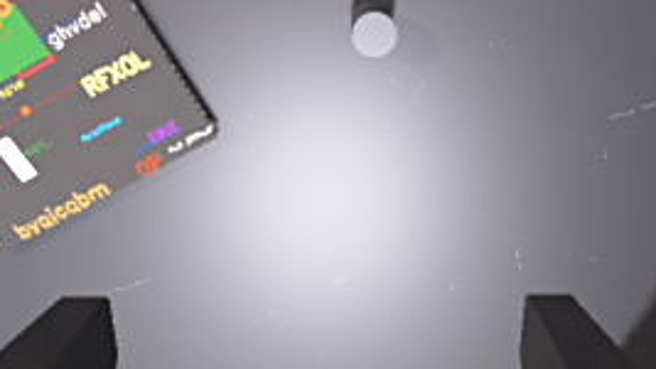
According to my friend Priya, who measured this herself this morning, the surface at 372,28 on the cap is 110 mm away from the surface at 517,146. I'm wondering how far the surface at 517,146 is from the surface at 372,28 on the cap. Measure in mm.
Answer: 110 mm
